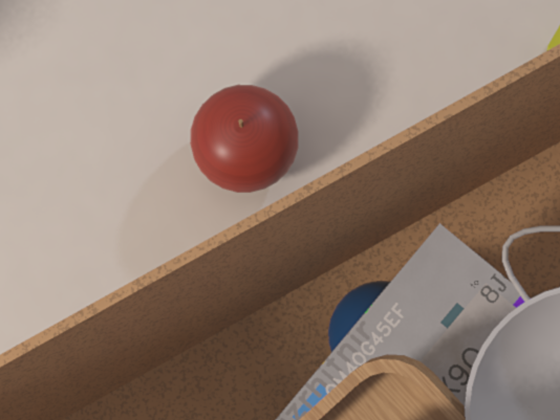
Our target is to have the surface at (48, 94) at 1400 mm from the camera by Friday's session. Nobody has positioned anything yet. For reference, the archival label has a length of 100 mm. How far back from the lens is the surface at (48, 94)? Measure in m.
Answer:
1.67 m
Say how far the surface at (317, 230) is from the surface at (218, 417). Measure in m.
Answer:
0.17 m
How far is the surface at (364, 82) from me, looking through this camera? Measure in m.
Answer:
1.66 m
